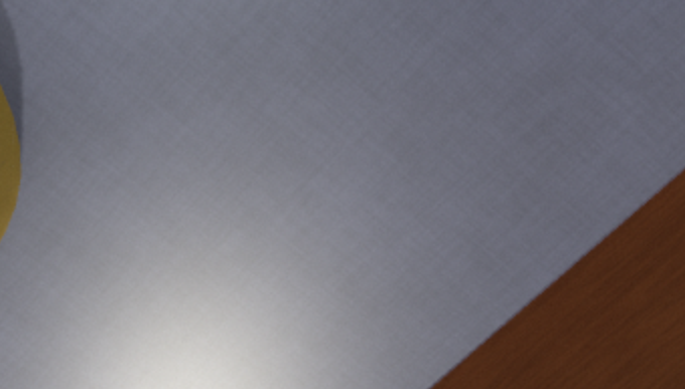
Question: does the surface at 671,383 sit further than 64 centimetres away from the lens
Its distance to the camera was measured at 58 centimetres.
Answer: no

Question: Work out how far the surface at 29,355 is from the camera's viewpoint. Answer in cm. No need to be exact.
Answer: 24

